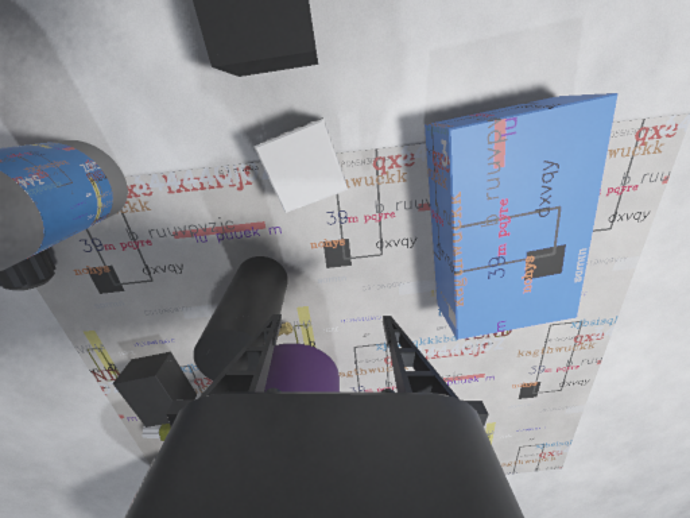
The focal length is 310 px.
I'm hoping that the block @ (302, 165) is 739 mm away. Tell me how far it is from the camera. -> 155 mm, roughly.
